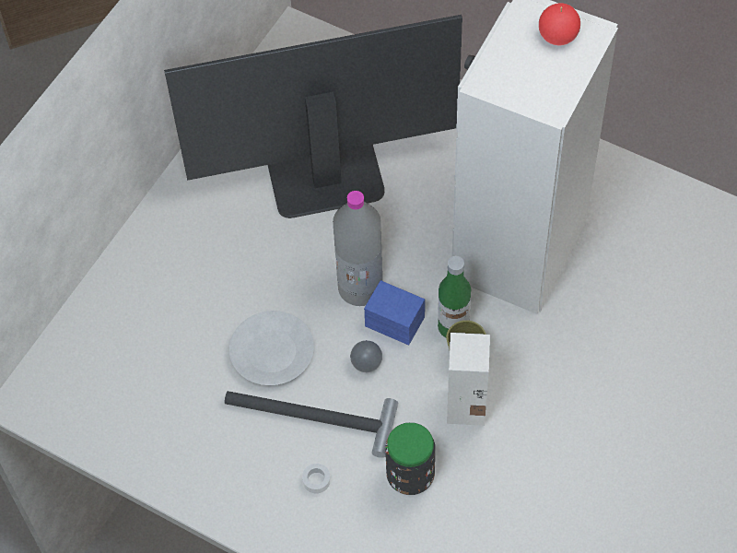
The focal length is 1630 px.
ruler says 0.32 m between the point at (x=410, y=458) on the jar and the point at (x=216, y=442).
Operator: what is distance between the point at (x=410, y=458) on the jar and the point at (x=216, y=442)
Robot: 0.32 m
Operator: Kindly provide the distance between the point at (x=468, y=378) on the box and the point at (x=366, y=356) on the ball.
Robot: 0.2 m
